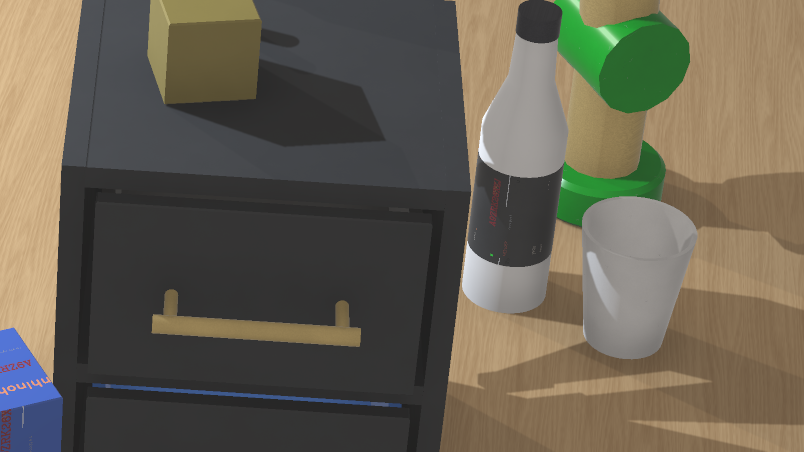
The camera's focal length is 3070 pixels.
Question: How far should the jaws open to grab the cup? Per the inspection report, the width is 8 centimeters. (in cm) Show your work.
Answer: True size: about 8.0 cm (as stated)
There's nothing to calculate: the width is 8.0 cm.
